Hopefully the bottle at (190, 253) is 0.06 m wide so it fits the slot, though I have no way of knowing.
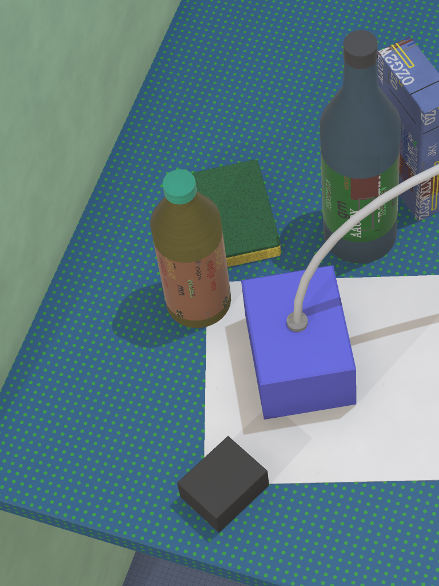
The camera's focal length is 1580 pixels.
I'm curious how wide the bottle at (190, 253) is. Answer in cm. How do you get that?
Distance from the camera ≈ 150.2 cm
Edges: (156, 254), (223, 242)
Apparent size = sqrt((223 - 156)^2 + (254 - 242)^2) = 68 px
Physical size = distance from the camera * apparent size / focal length = 150.2 * 68 / 1580 = 6.5 cm
